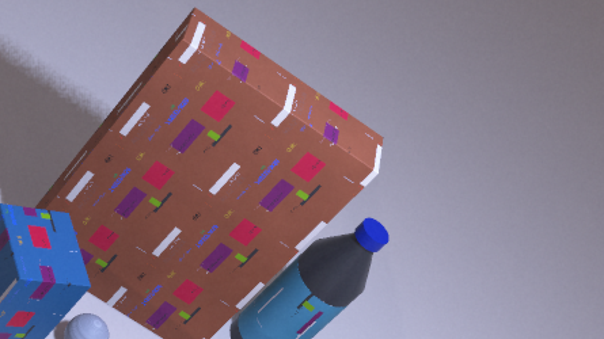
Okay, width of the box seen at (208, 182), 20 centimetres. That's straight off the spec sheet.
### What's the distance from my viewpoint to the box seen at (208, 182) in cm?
114.2 centimetres.

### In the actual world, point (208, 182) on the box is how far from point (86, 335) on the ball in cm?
16.8 centimetres.

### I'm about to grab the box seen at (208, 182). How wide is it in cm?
20 centimetres.

